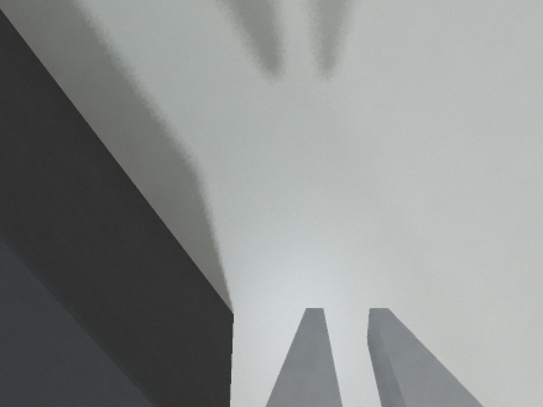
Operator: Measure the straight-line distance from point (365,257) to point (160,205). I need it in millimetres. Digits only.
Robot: 77
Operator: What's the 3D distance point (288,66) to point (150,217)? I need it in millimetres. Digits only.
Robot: 68
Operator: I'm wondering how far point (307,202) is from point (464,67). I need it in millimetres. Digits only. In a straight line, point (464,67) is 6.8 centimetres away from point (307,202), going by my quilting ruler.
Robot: 68
